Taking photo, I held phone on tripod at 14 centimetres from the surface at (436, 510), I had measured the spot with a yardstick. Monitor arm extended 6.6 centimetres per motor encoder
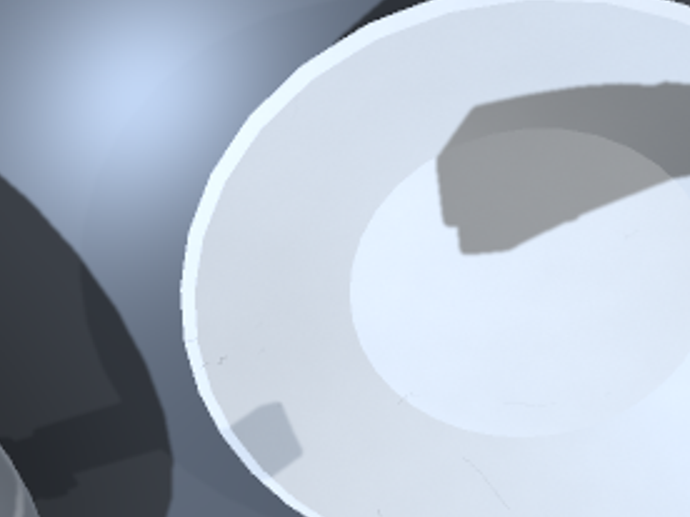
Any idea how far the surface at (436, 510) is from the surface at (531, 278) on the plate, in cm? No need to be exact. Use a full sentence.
Taking depth into account, the surface at (531, 278) on the plate and the surface at (436, 510) are 5 centimetres apart.

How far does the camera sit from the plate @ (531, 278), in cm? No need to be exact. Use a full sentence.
Relative to the camera, the plate @ (531, 278) sits at a depth of 12 centimetres.

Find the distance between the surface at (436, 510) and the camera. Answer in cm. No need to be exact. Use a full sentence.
The distance between the lens and the surface at (436, 510) is 14 centimetres.

